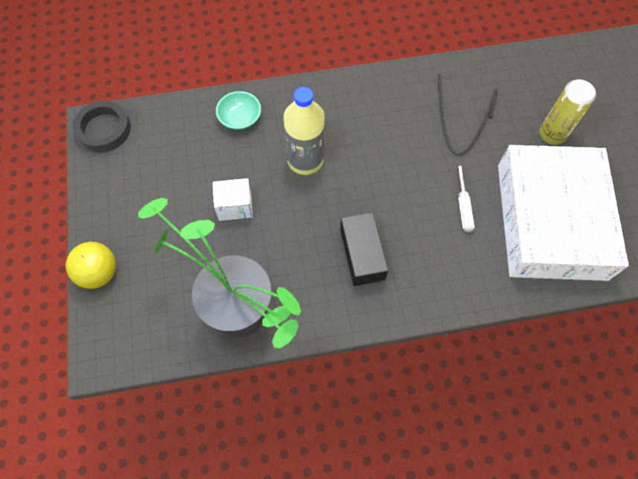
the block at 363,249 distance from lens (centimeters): 96.9
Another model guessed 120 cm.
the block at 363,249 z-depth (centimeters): 96.9
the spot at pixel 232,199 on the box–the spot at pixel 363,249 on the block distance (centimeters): 24.4
